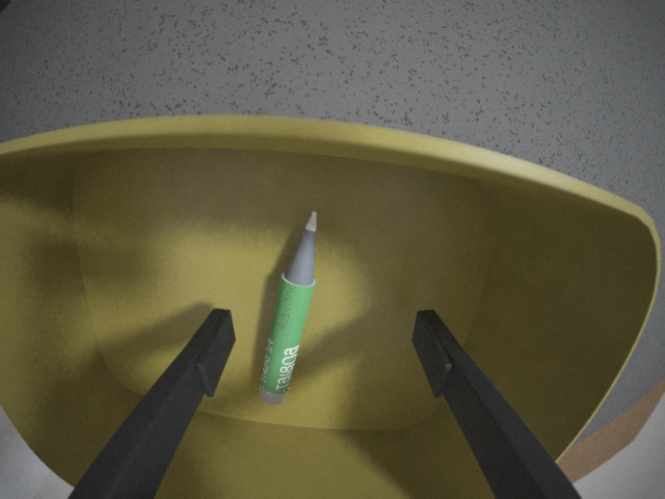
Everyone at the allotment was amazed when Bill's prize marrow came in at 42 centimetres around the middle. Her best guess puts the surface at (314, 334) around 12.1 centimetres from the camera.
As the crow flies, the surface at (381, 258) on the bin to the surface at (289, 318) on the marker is 4.8 centimetres.
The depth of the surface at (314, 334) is 13.9 centimetres.
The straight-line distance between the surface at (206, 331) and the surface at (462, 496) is 14.7 centimetres.
